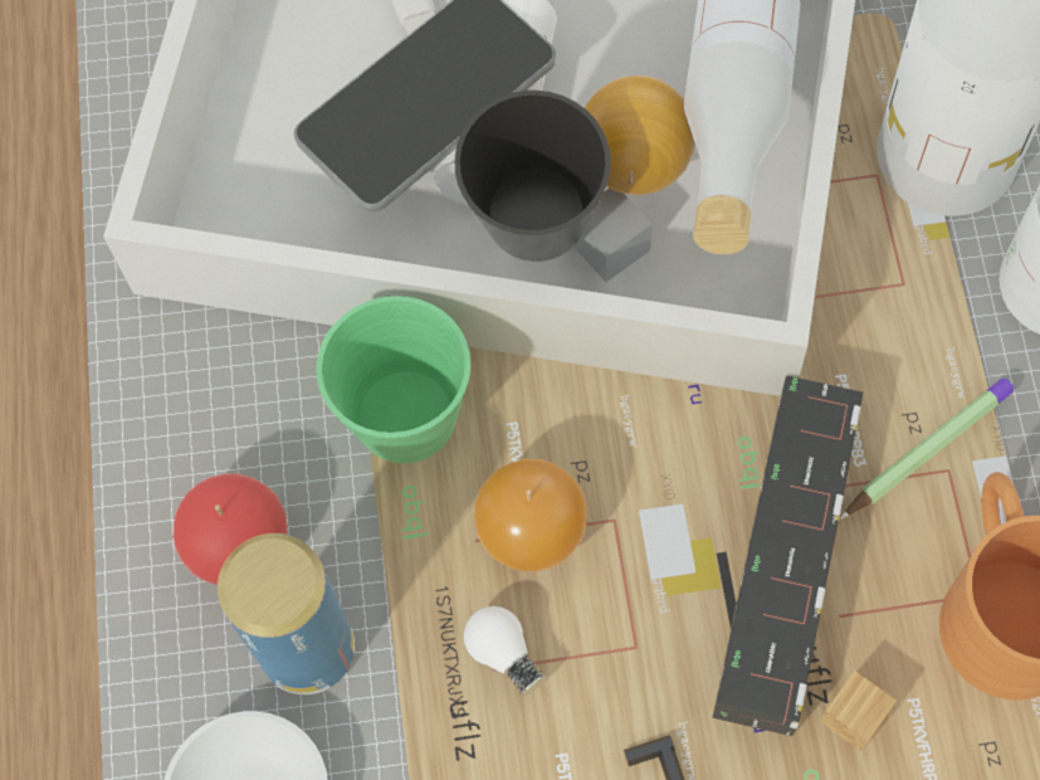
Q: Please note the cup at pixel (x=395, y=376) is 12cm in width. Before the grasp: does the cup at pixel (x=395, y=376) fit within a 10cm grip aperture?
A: No
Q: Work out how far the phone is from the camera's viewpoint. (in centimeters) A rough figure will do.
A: 149
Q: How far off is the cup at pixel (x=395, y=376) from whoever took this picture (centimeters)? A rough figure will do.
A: 149
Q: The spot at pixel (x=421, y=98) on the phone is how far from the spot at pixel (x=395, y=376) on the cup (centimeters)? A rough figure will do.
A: 23
